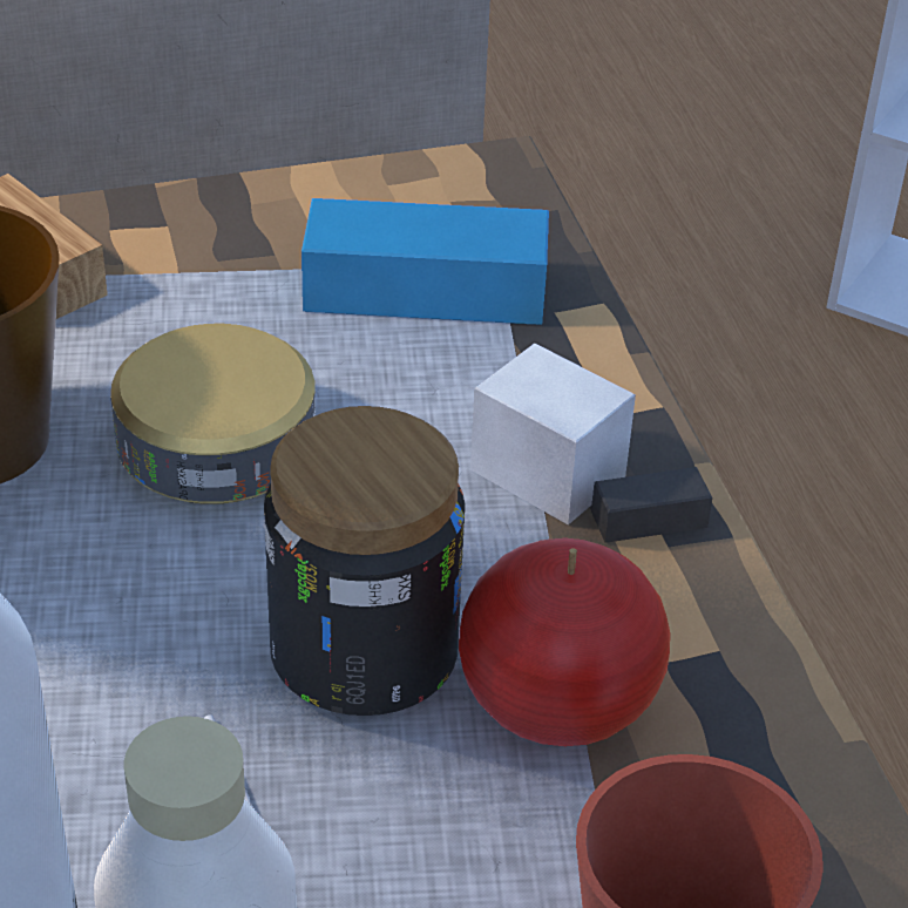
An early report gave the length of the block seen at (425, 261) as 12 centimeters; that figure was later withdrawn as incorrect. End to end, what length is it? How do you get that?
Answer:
Distance ≈ 87.6 cm
Opposite edges: (301, 254), (546, 267)
Apparent size = √((546 − 301)² + (267 − 254)²) = 245 px
Focal length ≈ 1960 px
Real size = distance × apparent size / focal length = 87.6 × 245 / 1960 = 10.9 cm
